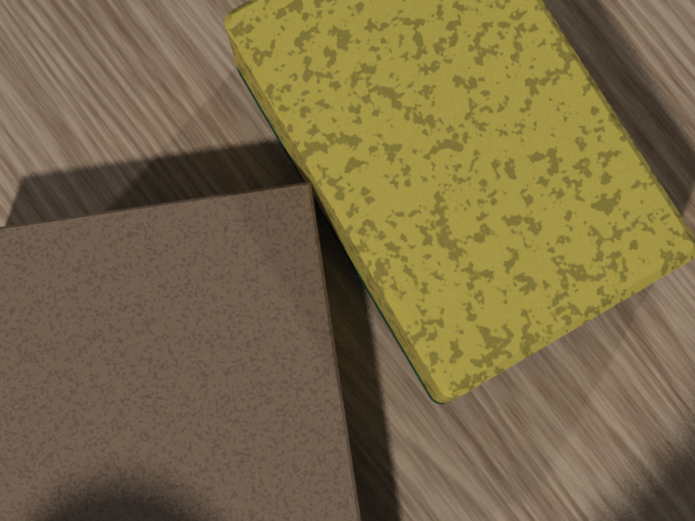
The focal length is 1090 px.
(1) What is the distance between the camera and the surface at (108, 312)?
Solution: 27 cm.
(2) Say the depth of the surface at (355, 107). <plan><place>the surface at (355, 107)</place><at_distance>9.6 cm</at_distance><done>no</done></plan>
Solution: 26.7 cm.
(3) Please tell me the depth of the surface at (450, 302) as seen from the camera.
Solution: 25.9 cm.
